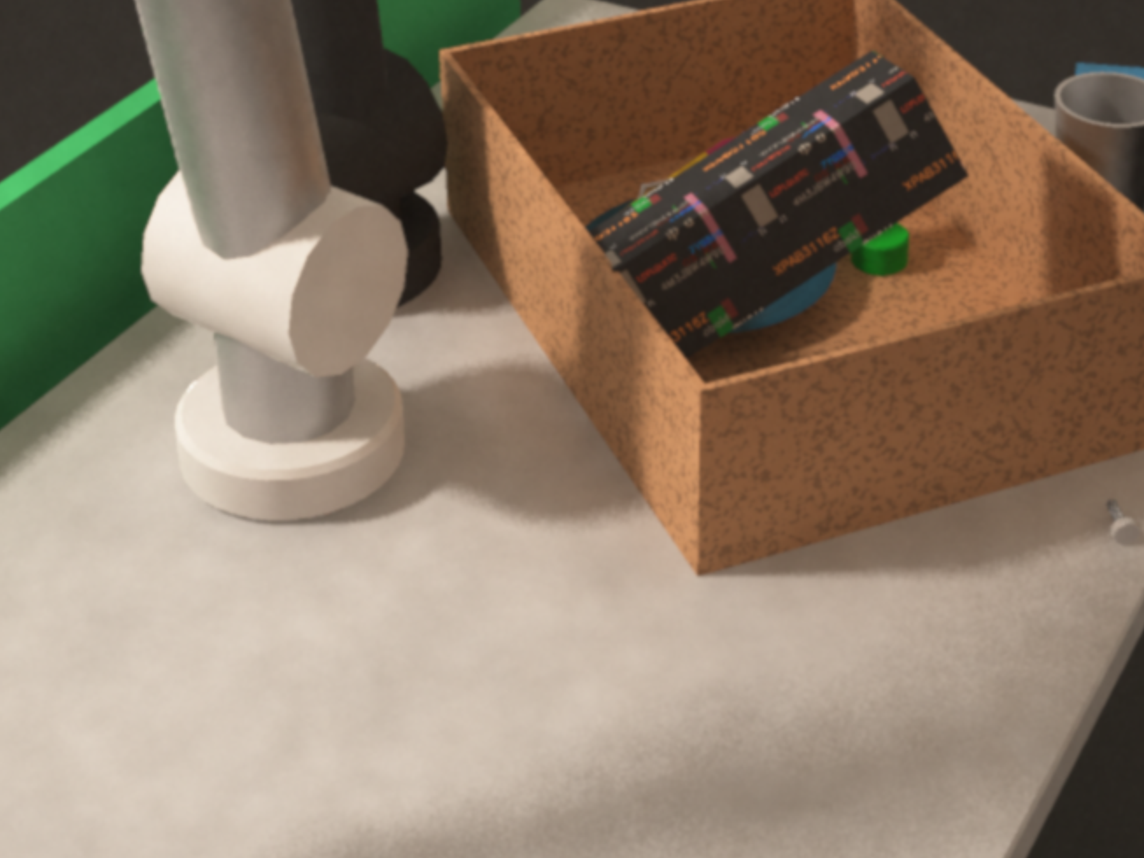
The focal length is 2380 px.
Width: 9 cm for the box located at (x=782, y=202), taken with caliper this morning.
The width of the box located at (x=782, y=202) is 9 cm.
